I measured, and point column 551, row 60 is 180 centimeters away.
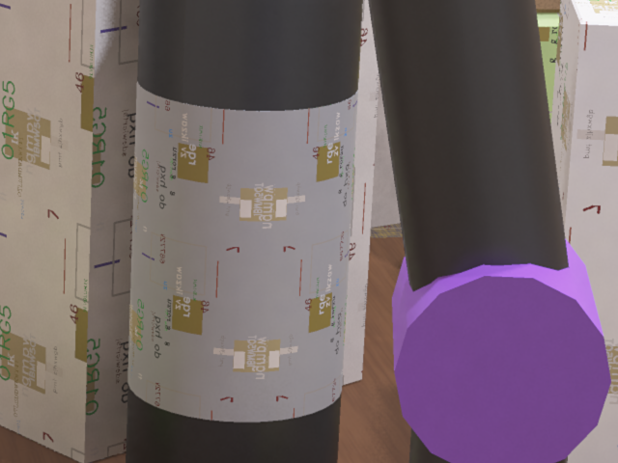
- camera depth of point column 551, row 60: 180 centimeters
